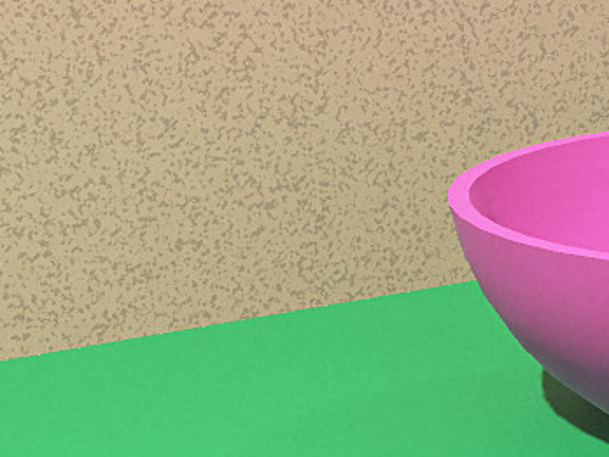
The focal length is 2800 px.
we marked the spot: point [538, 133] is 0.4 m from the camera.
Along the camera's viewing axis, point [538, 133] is 0.4 m out.
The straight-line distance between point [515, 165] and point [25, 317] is 0.07 m.
